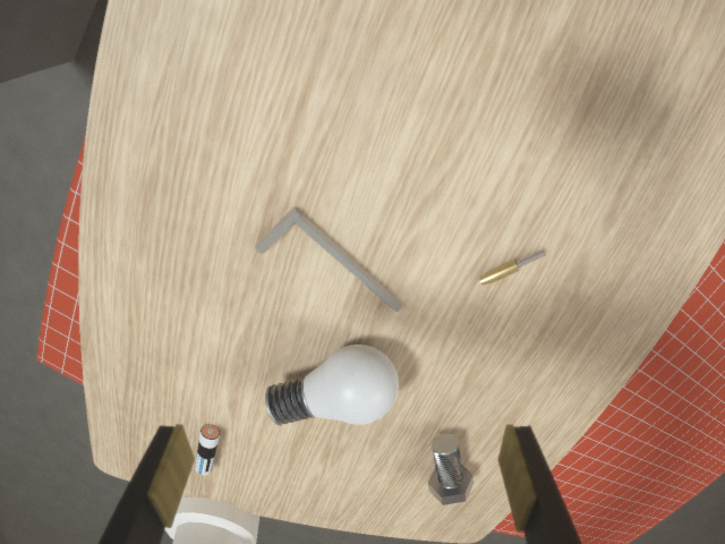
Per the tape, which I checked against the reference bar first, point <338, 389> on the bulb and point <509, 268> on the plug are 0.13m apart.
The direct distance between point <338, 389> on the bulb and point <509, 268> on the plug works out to 0.13m.
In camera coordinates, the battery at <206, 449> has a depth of 0.362m.
